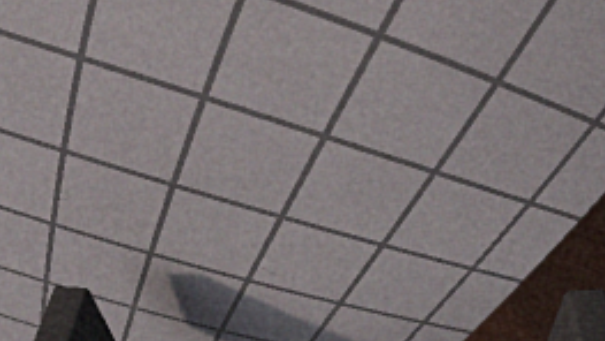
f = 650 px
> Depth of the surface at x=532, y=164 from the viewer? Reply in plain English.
The camera is separated from the surface at x=532, y=164 by 0.13 m.
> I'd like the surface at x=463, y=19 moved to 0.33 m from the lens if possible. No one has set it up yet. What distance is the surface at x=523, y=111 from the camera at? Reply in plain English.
The surface at x=523, y=111 is at a depth of 0.12 m.
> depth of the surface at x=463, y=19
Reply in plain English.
Along the camera's viewing axis, the surface at x=463, y=19 is 0.107 m out.
